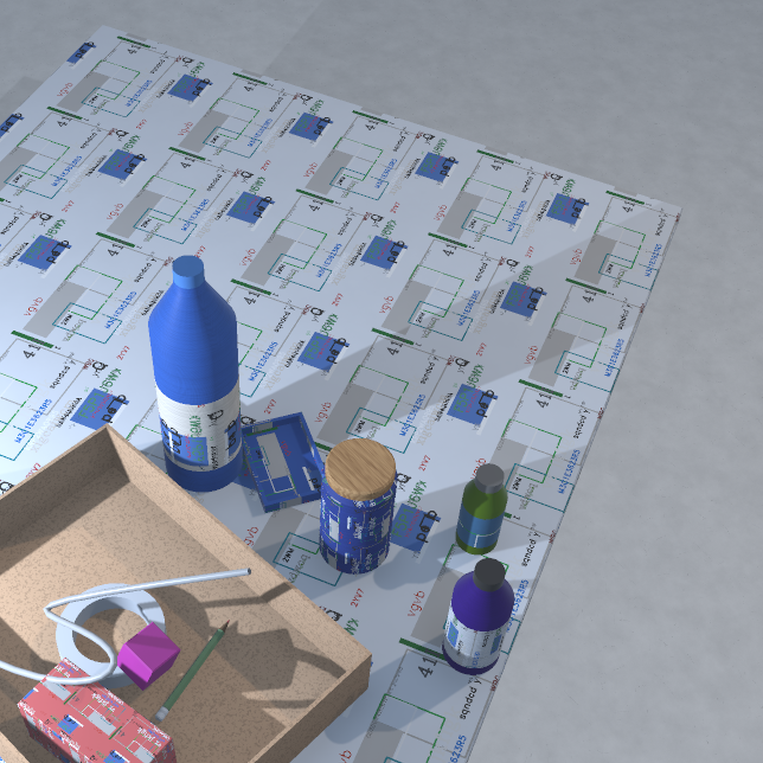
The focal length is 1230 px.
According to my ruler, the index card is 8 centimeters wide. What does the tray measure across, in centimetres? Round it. Around 8 centimeters
